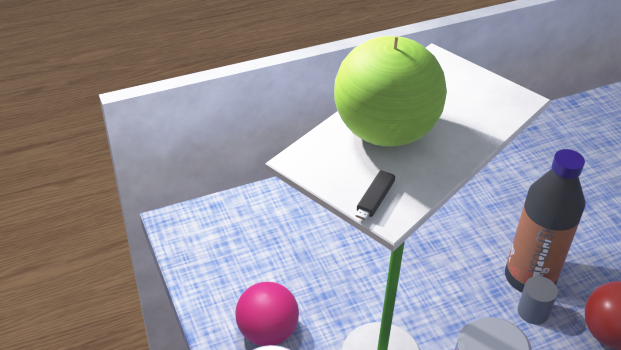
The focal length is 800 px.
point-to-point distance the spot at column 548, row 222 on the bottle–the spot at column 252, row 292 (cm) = 31.3
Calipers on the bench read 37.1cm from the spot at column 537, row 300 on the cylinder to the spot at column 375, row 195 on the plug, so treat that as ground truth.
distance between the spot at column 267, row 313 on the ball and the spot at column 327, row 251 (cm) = 16.3
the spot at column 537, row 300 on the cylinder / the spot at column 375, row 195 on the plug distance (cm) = 37.1
